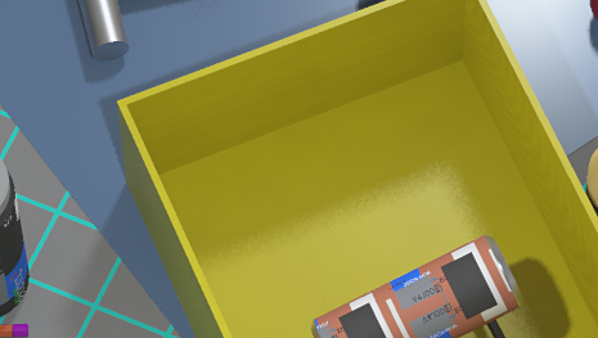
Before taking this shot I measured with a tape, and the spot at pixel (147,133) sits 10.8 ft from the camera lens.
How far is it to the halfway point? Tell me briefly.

That comes to 5.4 ft.

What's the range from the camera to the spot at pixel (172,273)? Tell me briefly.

The depth is 10.8 ft.

